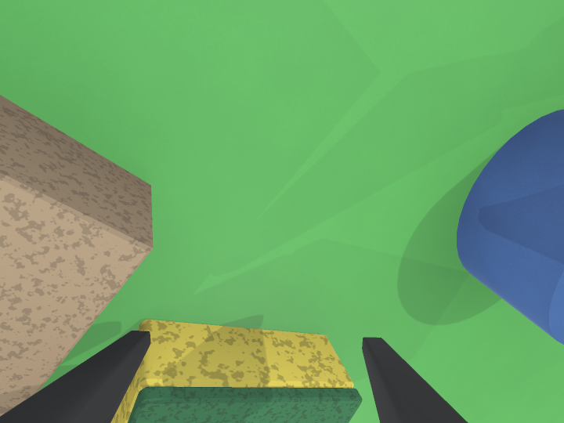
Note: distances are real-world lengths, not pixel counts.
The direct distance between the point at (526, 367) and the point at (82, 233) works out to 309 mm.
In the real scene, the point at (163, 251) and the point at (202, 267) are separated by 16 mm, point to point.
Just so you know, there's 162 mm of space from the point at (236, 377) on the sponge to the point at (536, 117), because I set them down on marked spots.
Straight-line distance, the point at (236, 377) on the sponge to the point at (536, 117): 162 mm.
